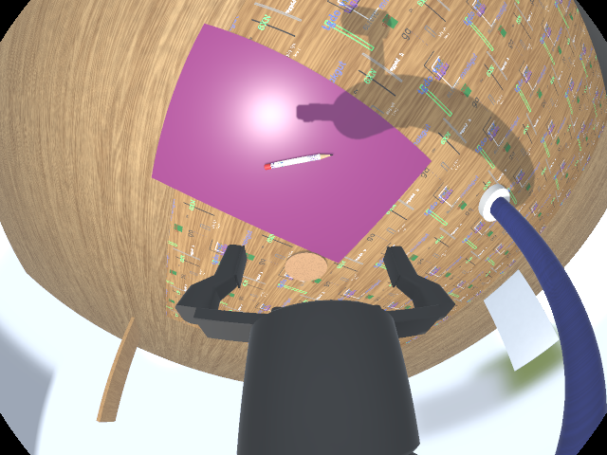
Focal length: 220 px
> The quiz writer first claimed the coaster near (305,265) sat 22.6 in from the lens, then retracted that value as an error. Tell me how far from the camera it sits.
18.8 in
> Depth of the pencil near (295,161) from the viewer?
13 in
